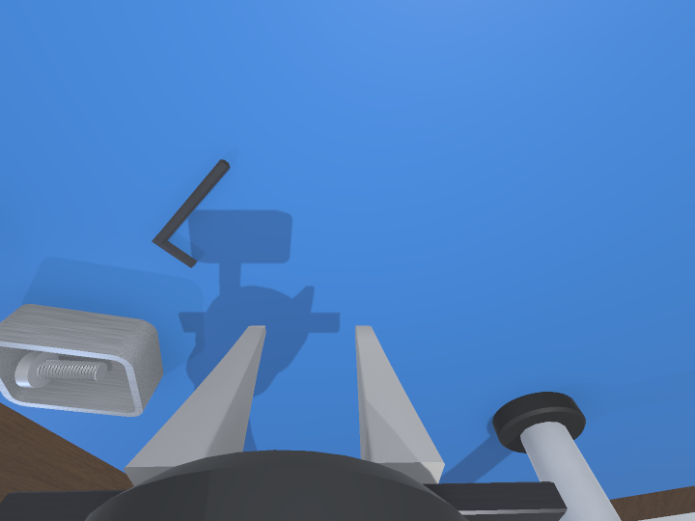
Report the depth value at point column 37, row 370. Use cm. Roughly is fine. roughly 26 cm
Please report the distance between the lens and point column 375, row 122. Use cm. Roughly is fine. roughly 18 cm
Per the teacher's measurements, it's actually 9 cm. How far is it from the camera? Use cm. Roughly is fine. 9 cm
